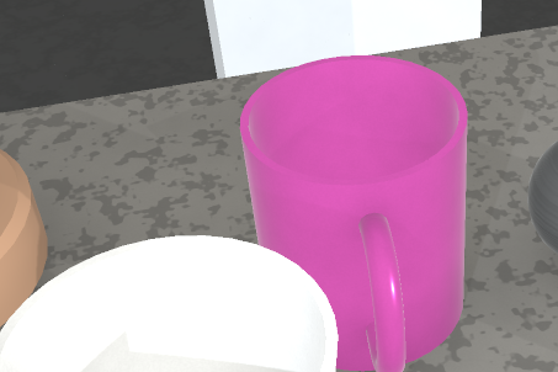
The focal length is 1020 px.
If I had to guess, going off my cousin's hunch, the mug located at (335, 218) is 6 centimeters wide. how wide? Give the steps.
Depth ≈ 37.0 cm
Opposite edges: (254, 215), (465, 219)
Span in pixels = √((465 - 254)² + (219 - 215)²) = 211 px
Actual span = depth · span in pixels / focal length = 37.0 · 211 / 1020 = 7.7 cm
